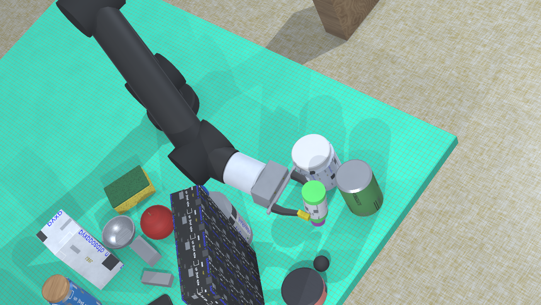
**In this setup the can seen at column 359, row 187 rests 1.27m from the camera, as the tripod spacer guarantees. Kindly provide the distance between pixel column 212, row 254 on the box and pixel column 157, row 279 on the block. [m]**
Around 0.3m.

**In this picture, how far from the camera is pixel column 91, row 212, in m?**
Around 1.54m.

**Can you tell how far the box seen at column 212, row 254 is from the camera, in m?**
Around 1.13m.

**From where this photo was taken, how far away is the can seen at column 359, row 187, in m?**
1.27m.

